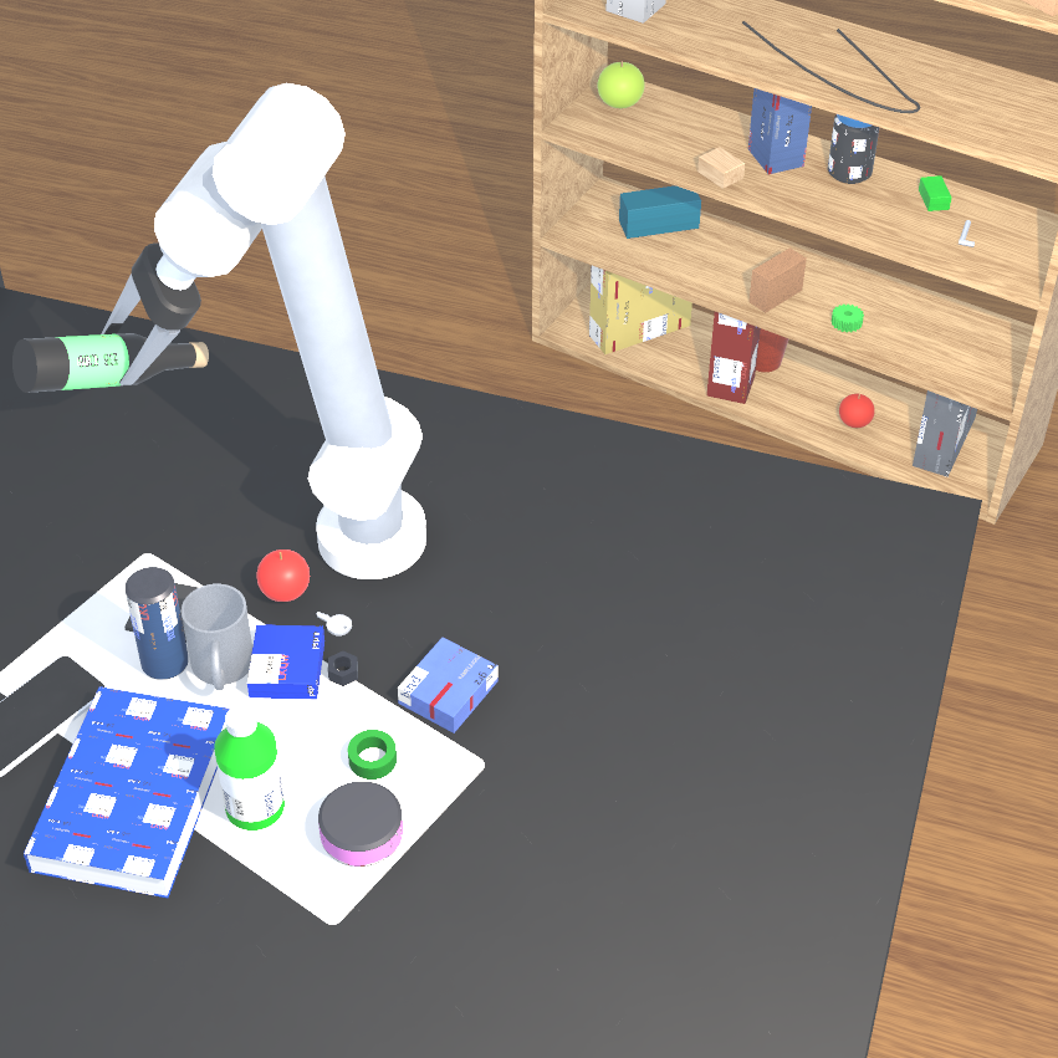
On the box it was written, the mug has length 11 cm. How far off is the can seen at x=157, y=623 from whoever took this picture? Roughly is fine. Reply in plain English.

It's 202 cm away.

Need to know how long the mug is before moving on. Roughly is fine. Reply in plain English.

11 cm end to end.

